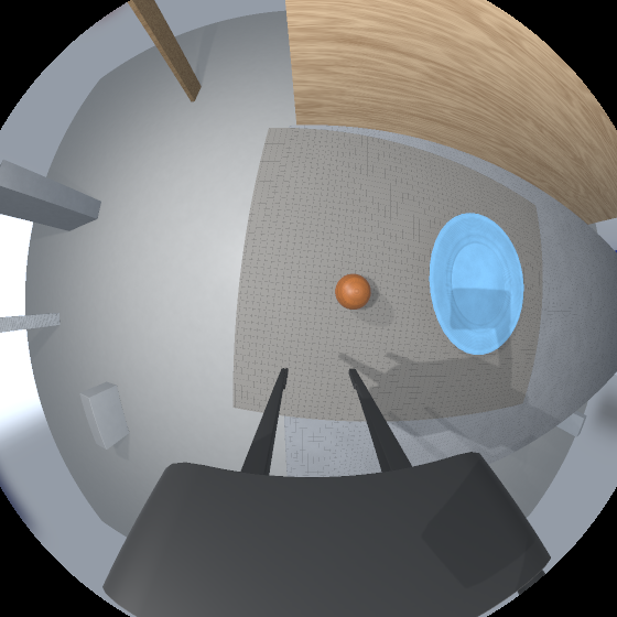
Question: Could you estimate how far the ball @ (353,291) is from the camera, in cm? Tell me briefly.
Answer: Approximately 23.7 cm.

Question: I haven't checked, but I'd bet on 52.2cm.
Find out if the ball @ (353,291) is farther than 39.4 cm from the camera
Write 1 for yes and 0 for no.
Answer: 0

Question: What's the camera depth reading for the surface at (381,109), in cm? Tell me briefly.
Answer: About 41.9 cm from the camera.

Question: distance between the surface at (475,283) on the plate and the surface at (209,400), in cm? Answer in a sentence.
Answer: That's roughly 148.1 cm.

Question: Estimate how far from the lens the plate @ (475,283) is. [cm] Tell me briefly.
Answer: 27.3 cm or so.

